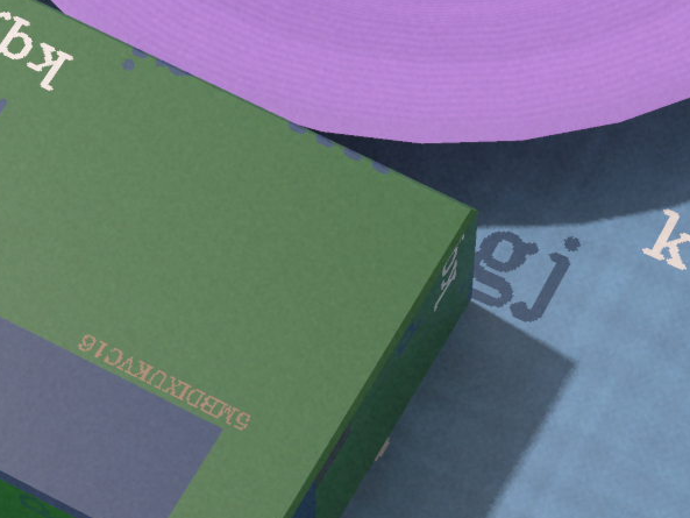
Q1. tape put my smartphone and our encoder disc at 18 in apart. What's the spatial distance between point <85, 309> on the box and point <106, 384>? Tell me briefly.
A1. Around 0.5 in, point to point.

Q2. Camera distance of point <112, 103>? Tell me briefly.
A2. Approximately 20.5 in.

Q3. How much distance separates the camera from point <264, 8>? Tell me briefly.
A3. Maybe 21.5 in.

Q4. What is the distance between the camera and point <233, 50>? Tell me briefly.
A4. 21.3 in, roughly.

